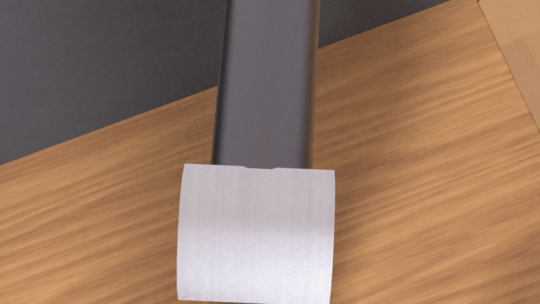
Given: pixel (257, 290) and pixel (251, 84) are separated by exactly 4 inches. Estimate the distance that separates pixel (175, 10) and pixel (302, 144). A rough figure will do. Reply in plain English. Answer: Straight line: 22 inches.
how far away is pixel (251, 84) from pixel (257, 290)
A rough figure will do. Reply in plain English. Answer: According to the information above, 4 inches.
